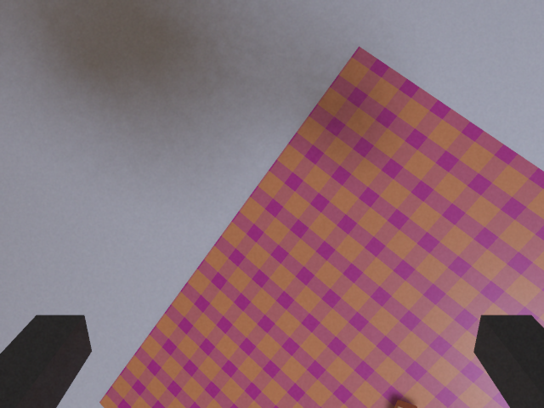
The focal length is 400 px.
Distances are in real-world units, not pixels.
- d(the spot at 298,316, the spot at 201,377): 7.4cm.
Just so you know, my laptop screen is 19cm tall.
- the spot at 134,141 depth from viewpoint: 24.9cm.
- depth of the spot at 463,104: 19.3cm.
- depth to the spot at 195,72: 23.4cm.
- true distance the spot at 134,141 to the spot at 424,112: 16.8cm.
